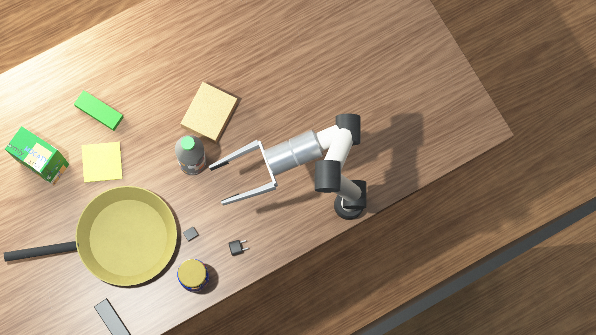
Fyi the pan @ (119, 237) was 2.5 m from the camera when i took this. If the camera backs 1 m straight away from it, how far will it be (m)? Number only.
3.5
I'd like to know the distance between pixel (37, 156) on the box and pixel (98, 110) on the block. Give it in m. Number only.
0.23
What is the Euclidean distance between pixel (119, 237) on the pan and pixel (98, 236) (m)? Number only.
0.05
